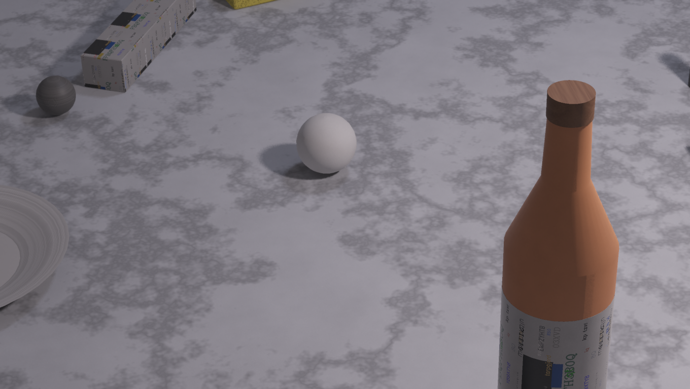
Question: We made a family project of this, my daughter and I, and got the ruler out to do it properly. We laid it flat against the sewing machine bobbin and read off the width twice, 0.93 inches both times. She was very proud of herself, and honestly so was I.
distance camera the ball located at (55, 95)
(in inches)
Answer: 58.8 inches

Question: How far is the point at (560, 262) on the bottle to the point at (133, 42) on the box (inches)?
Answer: 28.8 inches

